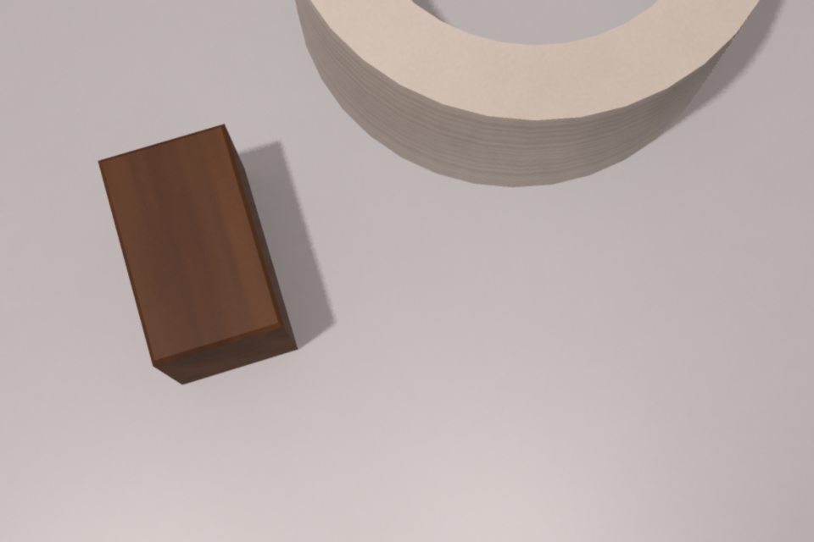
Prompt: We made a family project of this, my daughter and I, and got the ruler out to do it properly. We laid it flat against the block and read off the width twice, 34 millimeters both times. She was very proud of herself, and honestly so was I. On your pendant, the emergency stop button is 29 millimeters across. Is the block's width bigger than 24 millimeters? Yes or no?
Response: yes

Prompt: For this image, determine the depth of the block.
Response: around 284 millimeters

